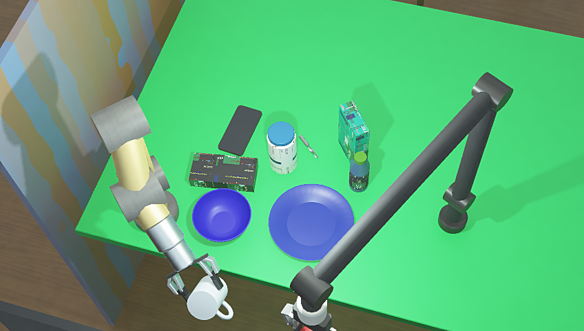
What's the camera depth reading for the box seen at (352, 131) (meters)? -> About 1.92 m.
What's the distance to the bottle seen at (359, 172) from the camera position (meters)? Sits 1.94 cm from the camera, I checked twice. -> That 1.94 cm doesn't fit this picture. I'd estimate 1.94 m.
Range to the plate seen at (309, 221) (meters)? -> About 1.98 m.
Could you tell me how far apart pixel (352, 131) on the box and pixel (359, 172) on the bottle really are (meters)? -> About 0.1 m.
